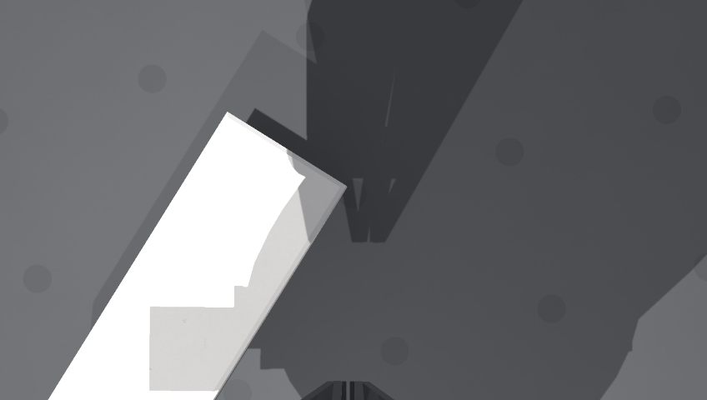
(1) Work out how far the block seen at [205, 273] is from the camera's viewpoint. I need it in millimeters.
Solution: About 164 millimeters
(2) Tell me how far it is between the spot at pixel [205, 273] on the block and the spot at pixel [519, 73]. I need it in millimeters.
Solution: About 112 millimeters
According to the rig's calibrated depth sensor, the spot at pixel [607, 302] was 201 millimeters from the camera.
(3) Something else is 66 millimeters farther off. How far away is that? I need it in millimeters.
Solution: 267 millimeters
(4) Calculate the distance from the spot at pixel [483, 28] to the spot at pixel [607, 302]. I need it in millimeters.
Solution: About 93 millimeters
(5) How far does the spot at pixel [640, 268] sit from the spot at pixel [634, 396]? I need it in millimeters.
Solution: About 39 millimeters
